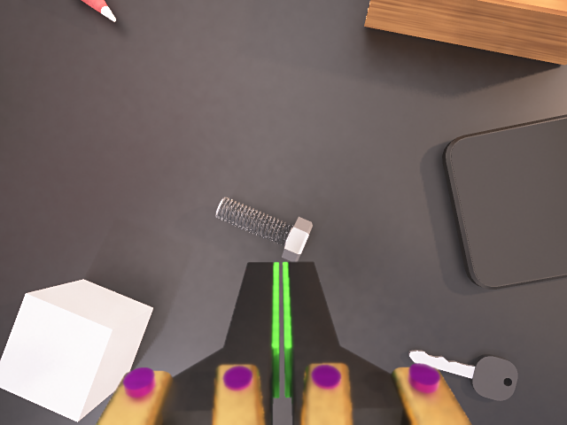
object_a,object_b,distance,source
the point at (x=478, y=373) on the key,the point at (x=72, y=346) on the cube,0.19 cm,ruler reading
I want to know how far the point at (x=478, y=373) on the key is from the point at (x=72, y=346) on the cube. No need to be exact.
About 0.19m, going by the photo. Is 0.19 cm a typo?

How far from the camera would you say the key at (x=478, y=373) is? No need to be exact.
0.18m

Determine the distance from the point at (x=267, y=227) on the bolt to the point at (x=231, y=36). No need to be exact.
0.1m

